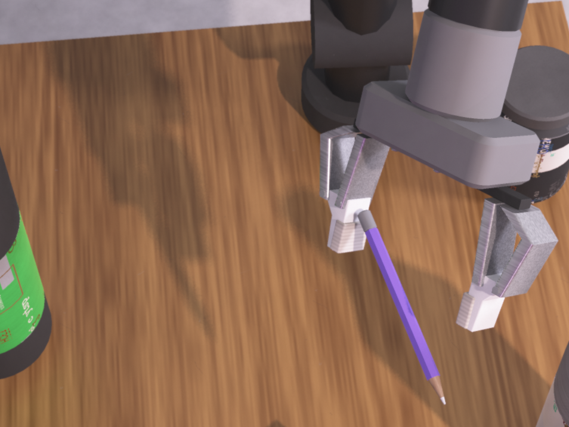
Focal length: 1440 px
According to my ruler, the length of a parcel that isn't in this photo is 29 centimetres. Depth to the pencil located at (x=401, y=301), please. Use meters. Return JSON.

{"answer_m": 0.856}

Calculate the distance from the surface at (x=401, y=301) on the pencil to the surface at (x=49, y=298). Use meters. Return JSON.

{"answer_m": 0.363}

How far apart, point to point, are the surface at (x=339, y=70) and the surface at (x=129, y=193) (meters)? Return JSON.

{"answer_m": 0.197}

